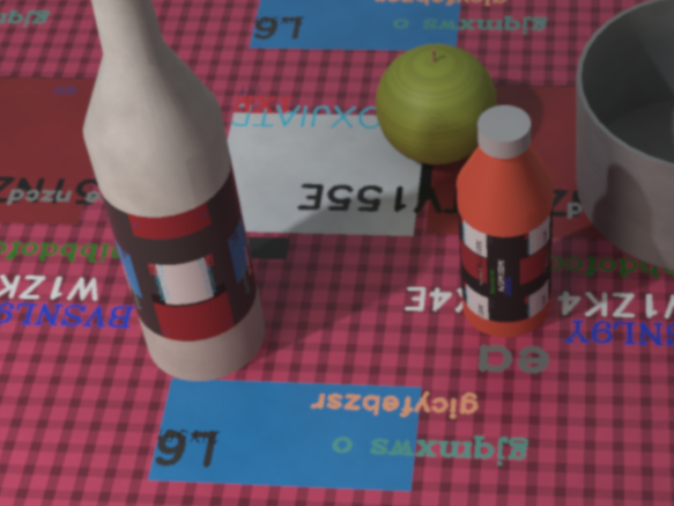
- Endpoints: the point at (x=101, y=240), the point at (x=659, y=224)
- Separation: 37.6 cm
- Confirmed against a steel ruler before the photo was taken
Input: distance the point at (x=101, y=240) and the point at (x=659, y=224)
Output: 37.6 cm
